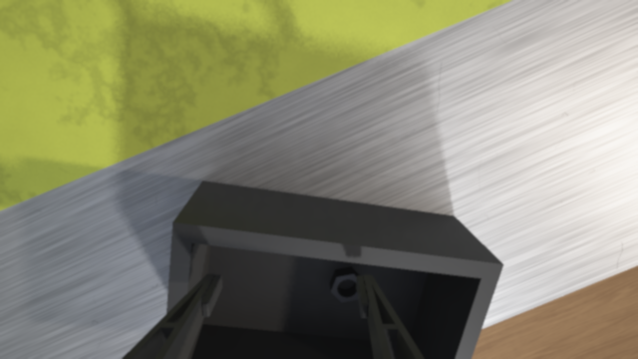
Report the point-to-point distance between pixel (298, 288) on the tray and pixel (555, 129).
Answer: 12.9cm
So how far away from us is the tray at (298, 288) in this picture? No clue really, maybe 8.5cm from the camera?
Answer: 17.5cm
